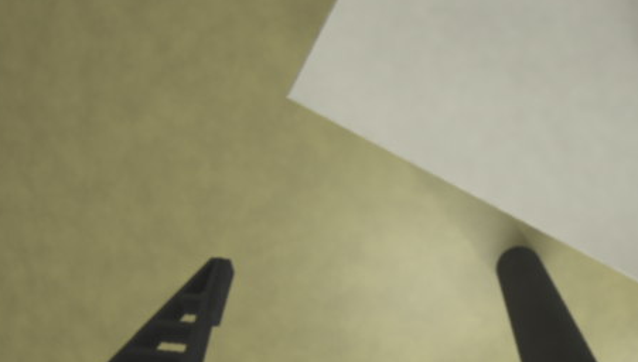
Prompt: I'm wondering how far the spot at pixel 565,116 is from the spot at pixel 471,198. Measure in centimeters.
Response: 84 cm

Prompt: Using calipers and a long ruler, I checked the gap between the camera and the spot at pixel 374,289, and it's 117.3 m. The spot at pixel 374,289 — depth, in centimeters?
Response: I think there's been a mix-up: it looks like 117.3 cm, not 117.3 m.

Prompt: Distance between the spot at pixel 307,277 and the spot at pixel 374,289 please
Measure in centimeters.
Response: 13.3 cm

